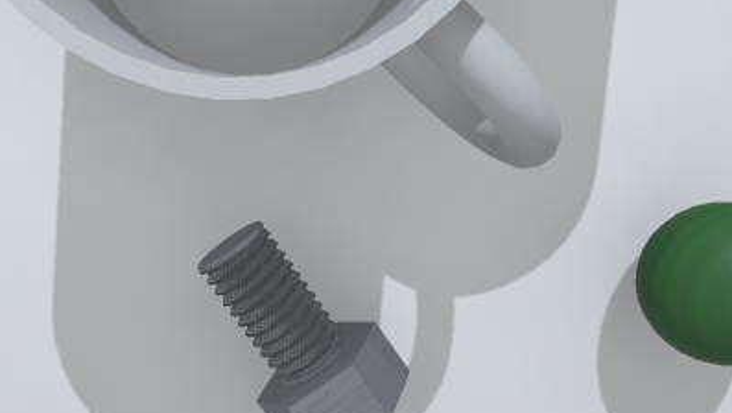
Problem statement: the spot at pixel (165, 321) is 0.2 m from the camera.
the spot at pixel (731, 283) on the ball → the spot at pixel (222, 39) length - 0.13 m
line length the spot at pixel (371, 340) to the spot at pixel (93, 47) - 0.11 m
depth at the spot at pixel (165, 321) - 0.2 m
